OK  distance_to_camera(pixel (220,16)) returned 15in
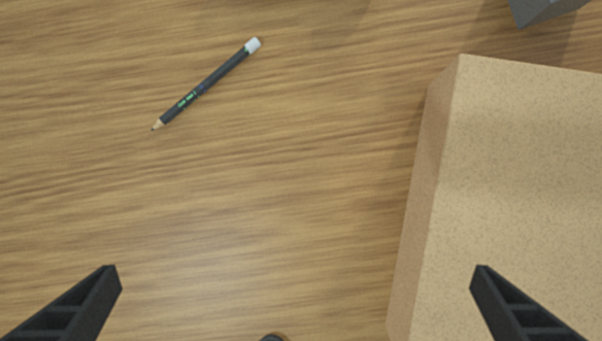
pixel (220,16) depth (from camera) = 15in
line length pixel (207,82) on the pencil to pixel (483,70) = 9.7in
